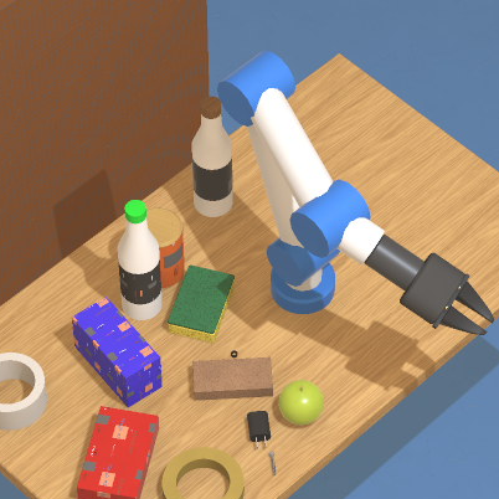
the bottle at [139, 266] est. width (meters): 0.06
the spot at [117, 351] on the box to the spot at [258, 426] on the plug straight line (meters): 0.23
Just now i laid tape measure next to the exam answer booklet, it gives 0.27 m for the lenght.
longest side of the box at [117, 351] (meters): 0.15
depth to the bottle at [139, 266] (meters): 3.36
